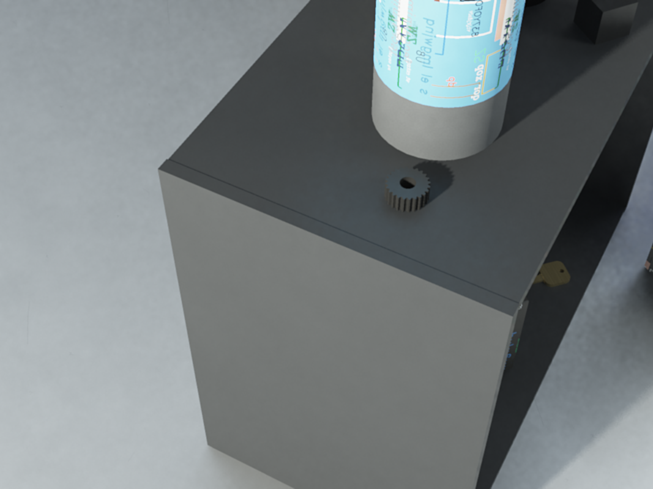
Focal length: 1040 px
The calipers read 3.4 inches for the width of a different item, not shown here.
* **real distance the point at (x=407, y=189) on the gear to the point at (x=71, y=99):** 23.9 inches
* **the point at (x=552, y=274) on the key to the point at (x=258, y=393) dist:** 12.7 inches
